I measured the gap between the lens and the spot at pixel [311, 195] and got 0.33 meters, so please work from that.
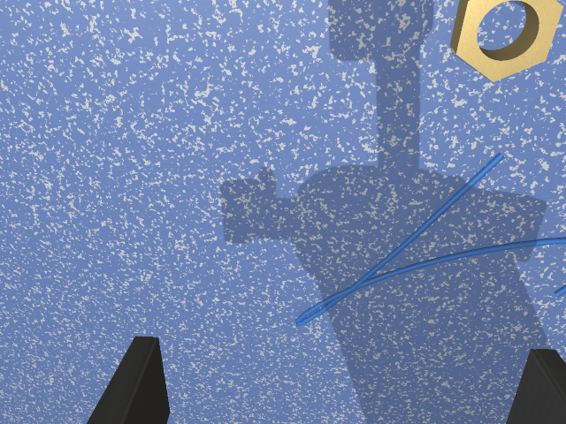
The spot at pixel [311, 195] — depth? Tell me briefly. Based on your figure, 0.33 meters.
